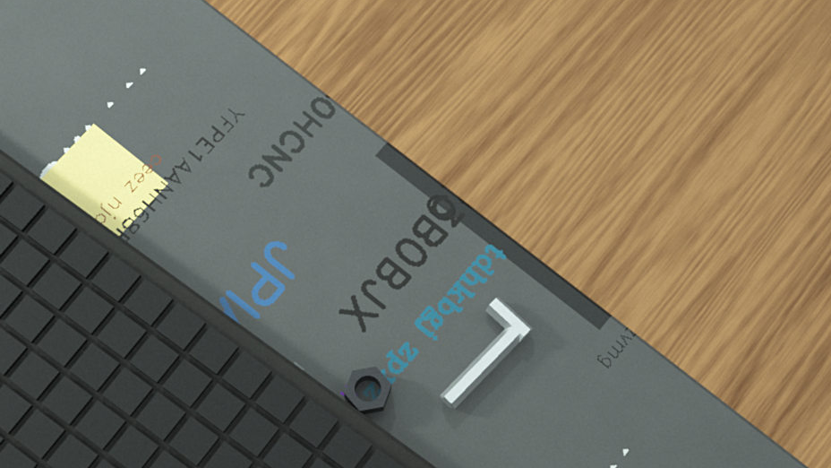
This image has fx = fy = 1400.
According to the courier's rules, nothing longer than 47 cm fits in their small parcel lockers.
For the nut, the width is 1.9 cm.
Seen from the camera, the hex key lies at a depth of 65.3 cm.
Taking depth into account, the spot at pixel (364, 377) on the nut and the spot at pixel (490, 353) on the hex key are 5.9 cm apart.
